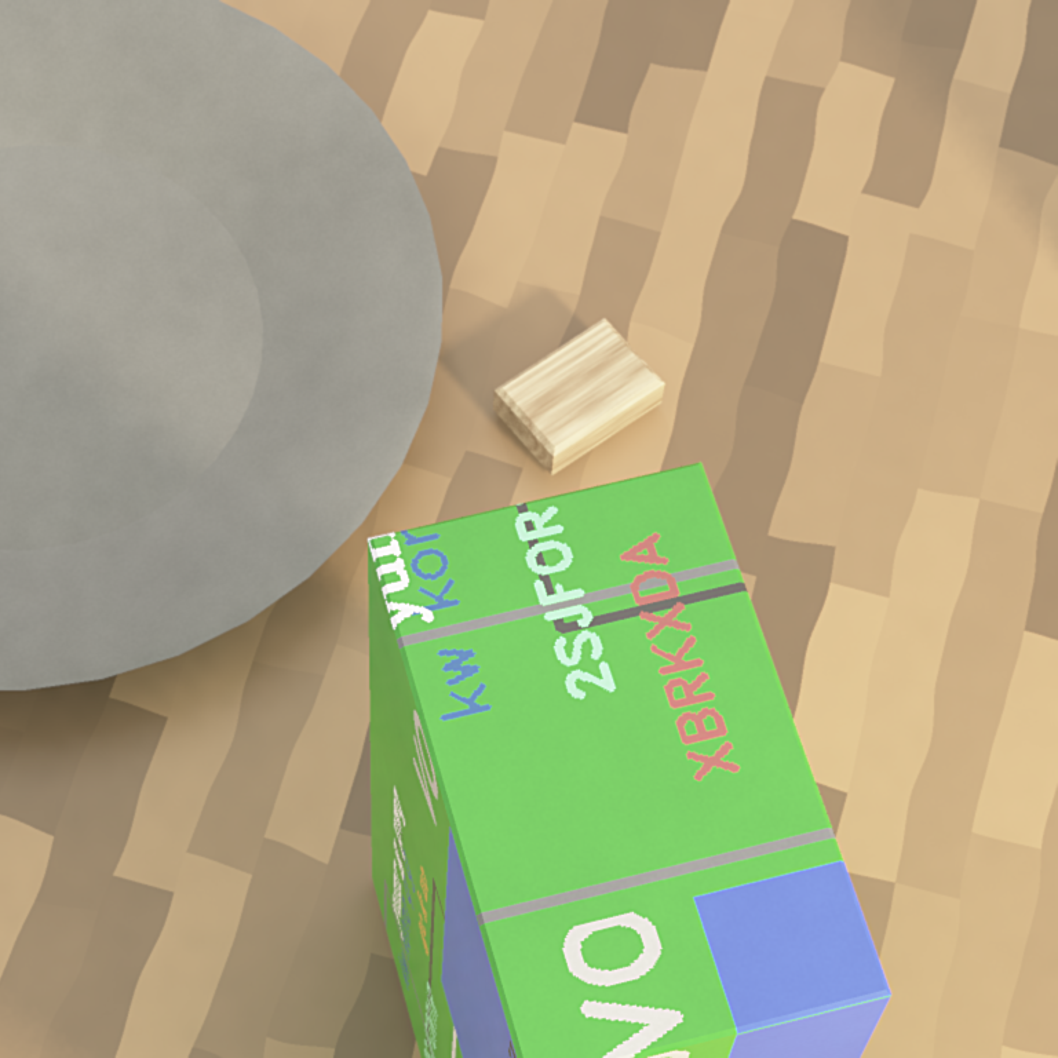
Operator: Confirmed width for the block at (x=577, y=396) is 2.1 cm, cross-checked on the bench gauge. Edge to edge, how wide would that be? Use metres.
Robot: 0.021 meters
